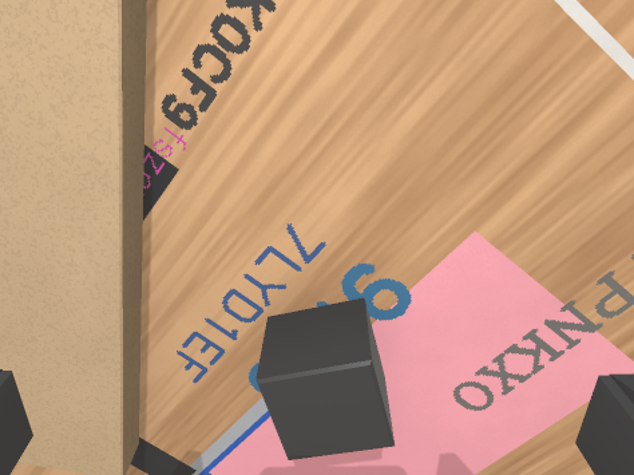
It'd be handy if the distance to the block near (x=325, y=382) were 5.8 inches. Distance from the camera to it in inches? Looks like 6.7 inches.
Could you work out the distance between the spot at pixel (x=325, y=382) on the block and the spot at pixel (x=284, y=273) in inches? About 1.9 inches.
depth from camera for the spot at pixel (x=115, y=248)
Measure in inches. It's roughly 6.7 inches from the lens.
